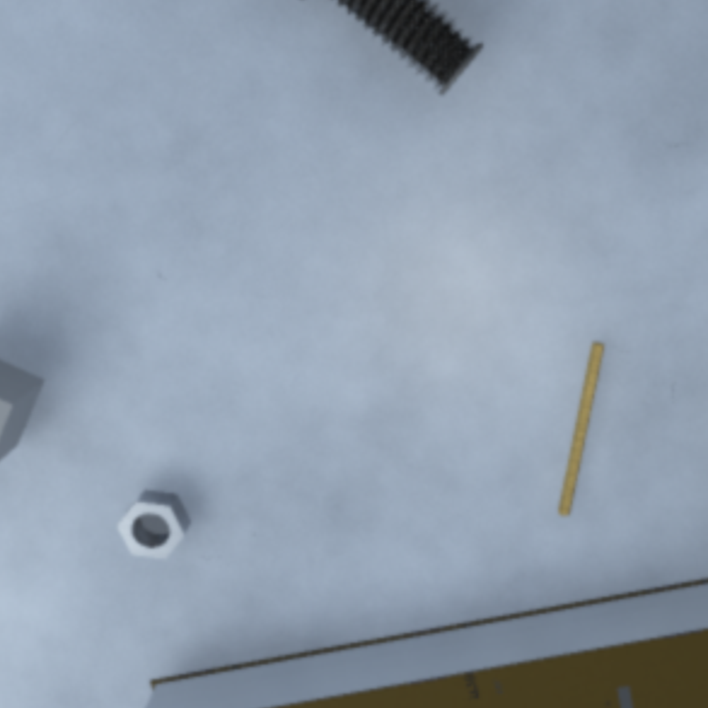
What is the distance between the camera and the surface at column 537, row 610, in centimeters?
The distance between the lens and the surface at column 537, row 610 is 35.1 centimeters.
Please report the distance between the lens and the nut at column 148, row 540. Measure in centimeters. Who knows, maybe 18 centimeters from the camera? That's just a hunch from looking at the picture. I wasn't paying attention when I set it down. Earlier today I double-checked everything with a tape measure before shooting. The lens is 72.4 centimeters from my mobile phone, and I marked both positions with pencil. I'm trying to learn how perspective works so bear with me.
The distance from the camera to the nut at column 148, row 540 is 35.1 centimeters.
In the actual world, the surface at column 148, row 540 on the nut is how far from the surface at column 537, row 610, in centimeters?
From the surface at column 148, row 540 on the nut to the surface at column 537, row 610 it is 13.6 centimeters.
